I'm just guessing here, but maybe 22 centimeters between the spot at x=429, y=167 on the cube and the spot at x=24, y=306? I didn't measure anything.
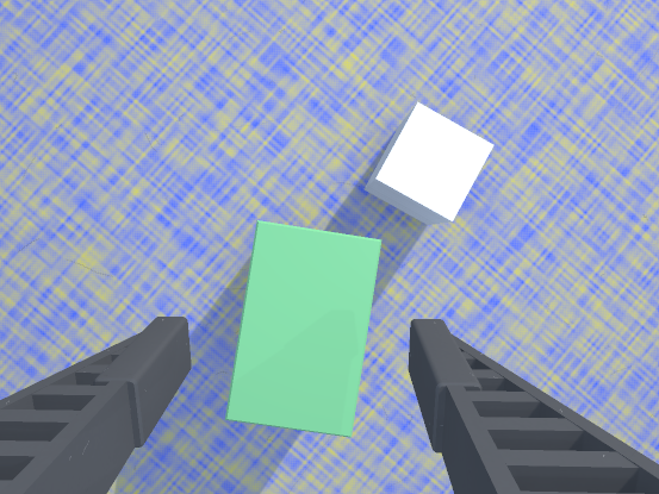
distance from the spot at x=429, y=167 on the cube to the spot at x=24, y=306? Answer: ~21.9 centimeters
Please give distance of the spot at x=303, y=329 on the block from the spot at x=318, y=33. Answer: ~16.4 centimeters
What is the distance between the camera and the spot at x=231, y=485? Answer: ~23.1 centimeters
